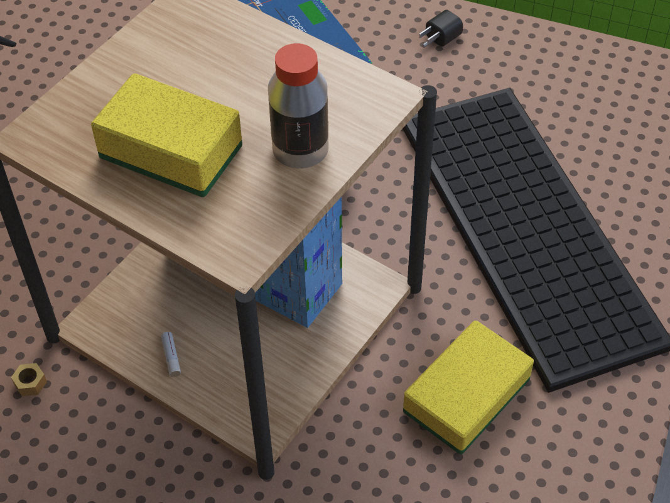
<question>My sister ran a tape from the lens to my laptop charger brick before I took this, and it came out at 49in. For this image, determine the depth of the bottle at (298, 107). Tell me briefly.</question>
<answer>In camera coordinates, the bottle at (298, 107) has a depth of 33.9in.</answer>
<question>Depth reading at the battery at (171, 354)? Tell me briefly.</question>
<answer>The distance between the lens and the battery at (171, 354) is 43.5in.</answer>
